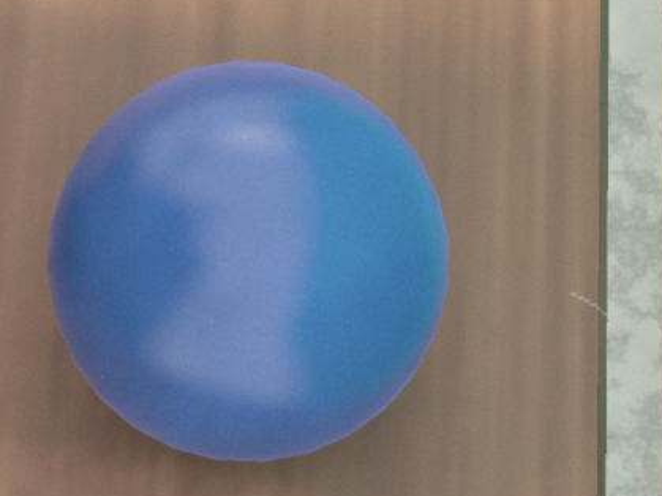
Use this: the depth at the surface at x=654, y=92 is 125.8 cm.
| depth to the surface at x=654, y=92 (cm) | 125.8 |
